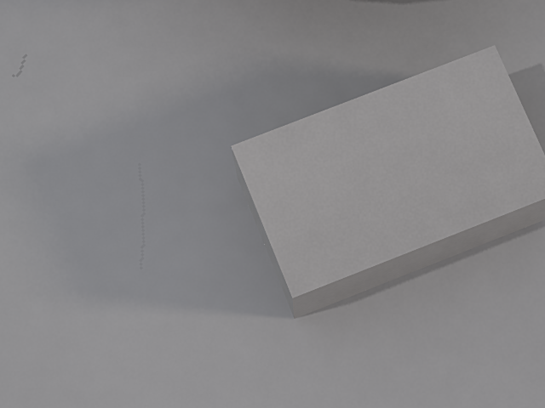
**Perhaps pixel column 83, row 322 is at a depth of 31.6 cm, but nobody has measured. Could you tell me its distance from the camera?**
~39.1 cm

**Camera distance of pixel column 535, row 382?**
~38.4 cm

